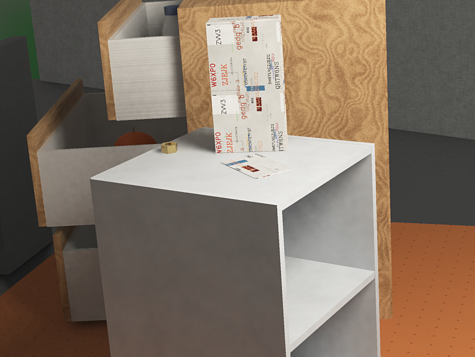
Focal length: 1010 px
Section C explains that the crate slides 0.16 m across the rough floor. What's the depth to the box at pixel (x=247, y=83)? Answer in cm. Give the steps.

Physical span: about 16.9 cm
Opposite edges: (243, 16), (250, 151)
Span in pixels = sqrt((250 - 243)^2 + (151 - 16)^2) = 135 px
Depth = focal length * physical span / span in pixels = 1010 * 16.9 / 135 = 126.4 cm
